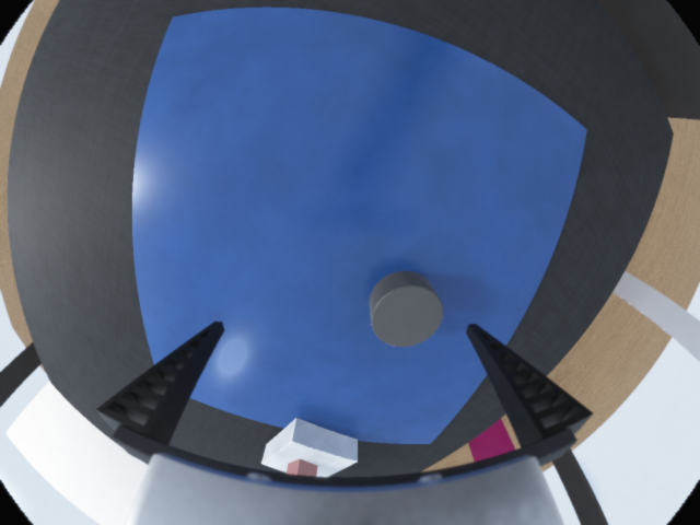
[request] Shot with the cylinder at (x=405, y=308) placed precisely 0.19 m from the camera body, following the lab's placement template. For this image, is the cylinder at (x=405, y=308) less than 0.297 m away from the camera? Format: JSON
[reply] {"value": true}
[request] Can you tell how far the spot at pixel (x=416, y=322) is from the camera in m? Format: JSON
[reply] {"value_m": 0.194}
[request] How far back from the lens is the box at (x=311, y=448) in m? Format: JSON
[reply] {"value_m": 0.256}
